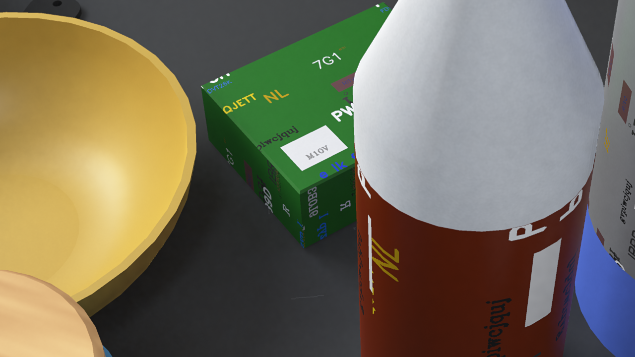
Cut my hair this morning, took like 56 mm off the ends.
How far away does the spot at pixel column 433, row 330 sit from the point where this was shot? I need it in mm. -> 331 mm
